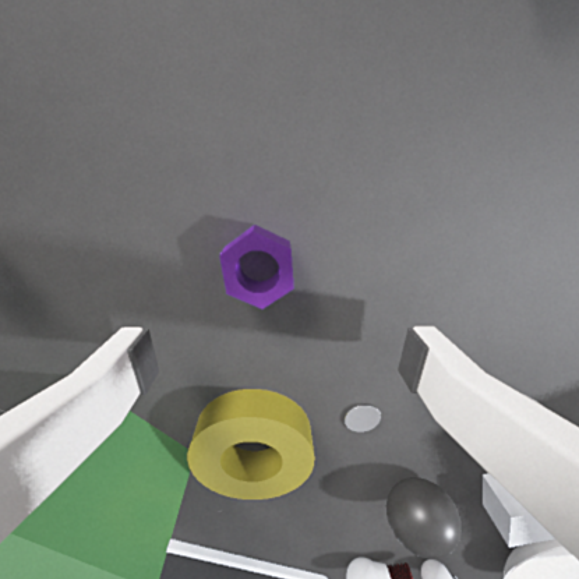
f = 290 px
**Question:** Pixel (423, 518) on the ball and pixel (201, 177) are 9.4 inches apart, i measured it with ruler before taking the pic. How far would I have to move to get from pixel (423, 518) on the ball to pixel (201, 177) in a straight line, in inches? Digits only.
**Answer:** 9.4

